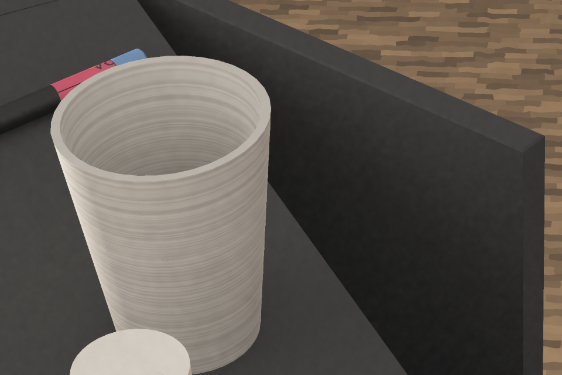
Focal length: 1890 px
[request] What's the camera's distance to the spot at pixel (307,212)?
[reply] About 33.5 in
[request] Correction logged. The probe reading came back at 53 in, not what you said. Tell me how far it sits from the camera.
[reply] 53 in
